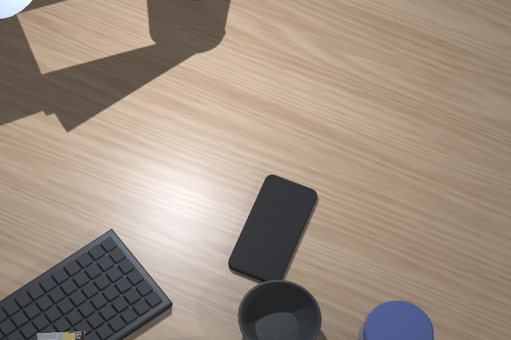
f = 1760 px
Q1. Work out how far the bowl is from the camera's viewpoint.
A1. Around 2.22 metres

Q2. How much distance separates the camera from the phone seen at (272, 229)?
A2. Around 2.27 metres

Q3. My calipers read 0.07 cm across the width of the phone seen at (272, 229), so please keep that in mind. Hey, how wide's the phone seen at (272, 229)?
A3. Roughly 0.07 metres. The 0.07 cm figure must have the wrong number or unit.

